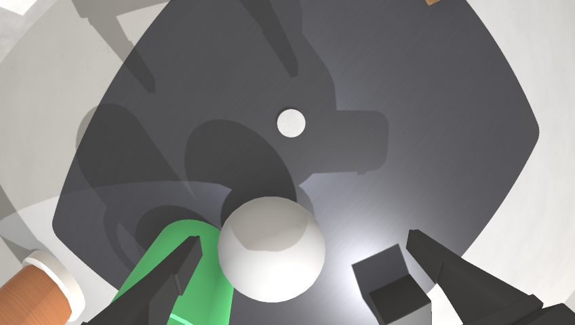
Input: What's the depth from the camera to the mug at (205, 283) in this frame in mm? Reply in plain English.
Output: I'd estimate 124 millimetres.
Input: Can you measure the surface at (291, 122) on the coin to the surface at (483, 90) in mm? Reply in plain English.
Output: The distance is about 176 millimetres.
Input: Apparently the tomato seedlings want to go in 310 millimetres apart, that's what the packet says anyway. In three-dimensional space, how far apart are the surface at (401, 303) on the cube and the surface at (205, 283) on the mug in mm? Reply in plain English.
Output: Estimated: 162 millimetres.
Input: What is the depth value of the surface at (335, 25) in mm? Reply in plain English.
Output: Close to 157 millimetres.
